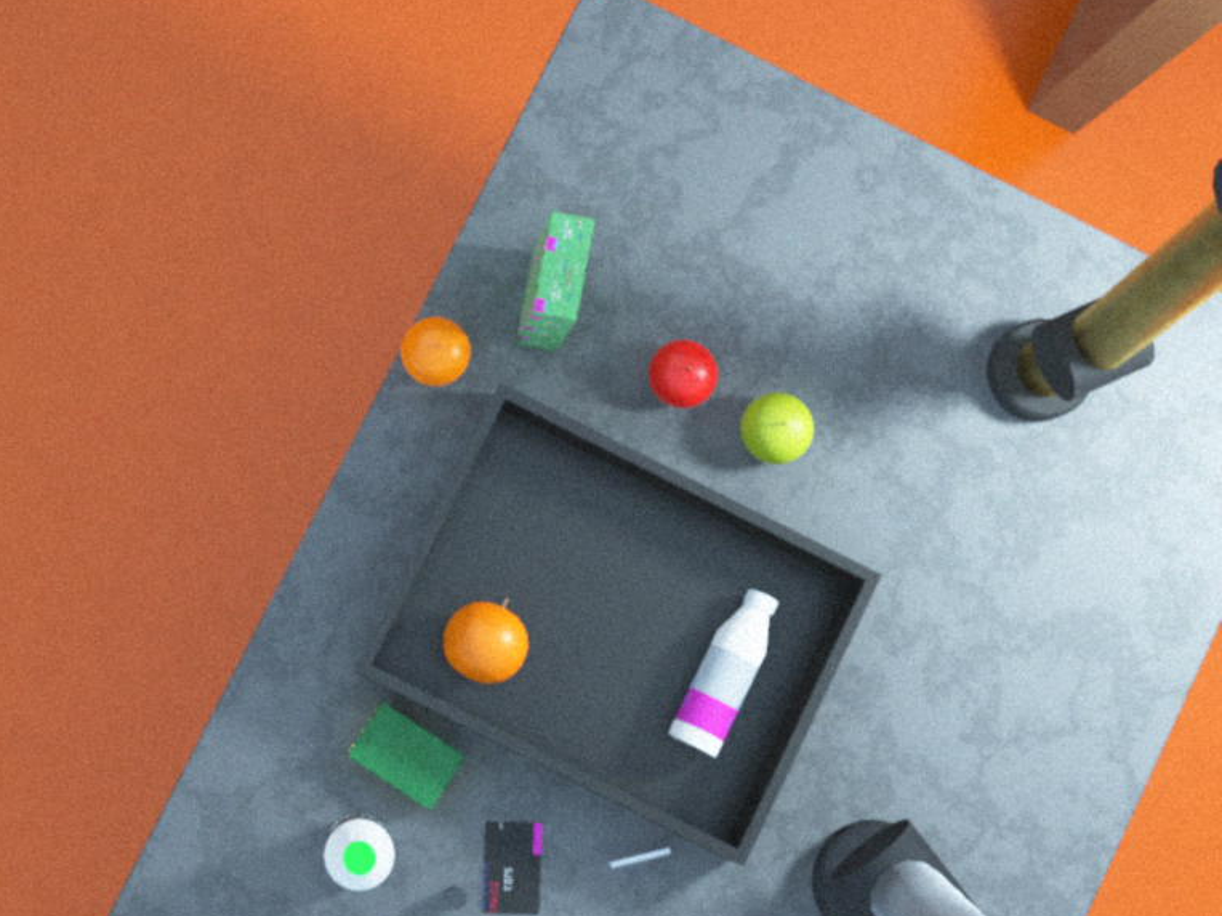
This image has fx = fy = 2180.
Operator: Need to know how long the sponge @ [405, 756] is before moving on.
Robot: 9 cm
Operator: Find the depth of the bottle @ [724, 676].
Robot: 204 cm
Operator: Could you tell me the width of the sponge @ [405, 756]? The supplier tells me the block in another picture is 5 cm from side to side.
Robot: 6 cm
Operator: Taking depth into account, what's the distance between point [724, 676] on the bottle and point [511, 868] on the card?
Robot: 27 cm
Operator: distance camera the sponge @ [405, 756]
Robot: 204 cm
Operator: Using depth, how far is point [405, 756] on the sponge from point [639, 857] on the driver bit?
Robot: 24 cm
